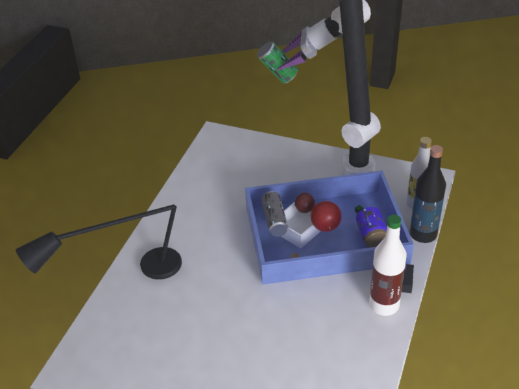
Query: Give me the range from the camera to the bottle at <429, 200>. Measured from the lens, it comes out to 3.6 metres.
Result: 3.6 metres
